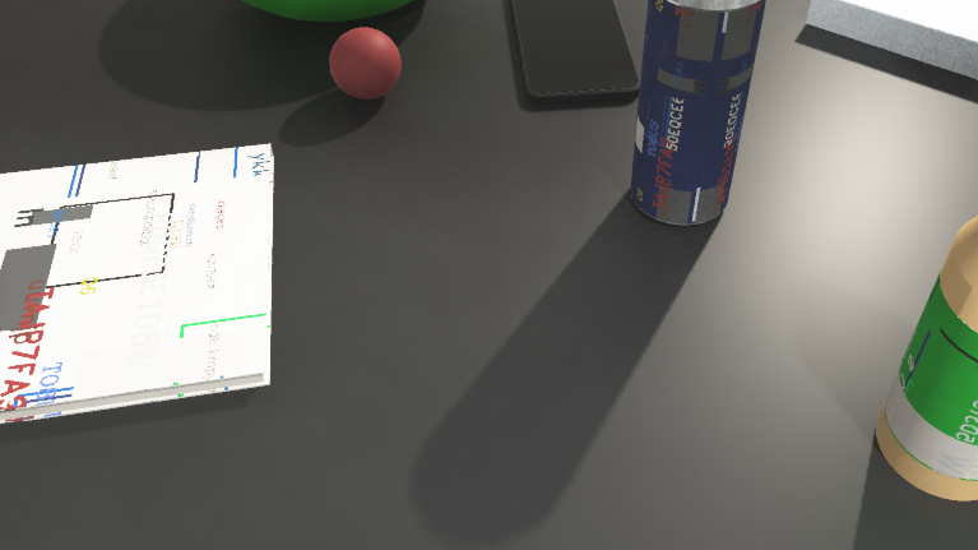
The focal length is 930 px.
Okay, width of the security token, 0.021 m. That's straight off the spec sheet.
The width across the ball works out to 0.041 m.
